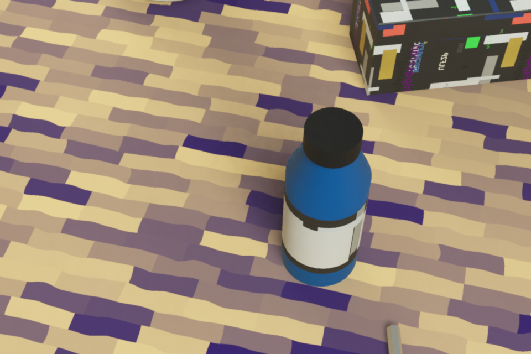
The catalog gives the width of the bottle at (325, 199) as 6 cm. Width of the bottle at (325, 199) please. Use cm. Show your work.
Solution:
True size ≈ 6.0 cm (your figure)
So the width is 6.0 cm.
